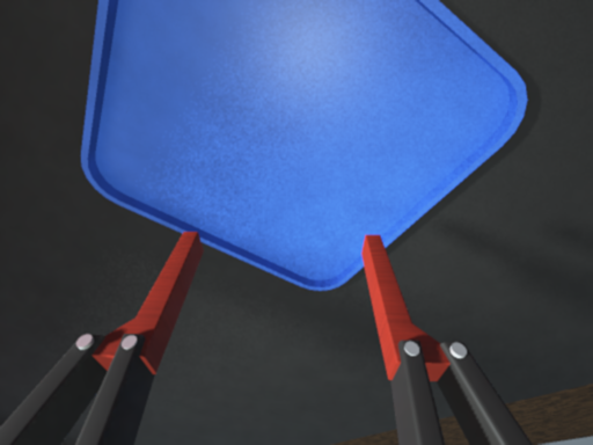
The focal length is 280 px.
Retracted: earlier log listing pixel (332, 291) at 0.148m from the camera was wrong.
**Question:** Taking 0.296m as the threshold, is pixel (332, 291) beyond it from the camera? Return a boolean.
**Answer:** True

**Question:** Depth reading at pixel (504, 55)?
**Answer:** 0.2m or so.

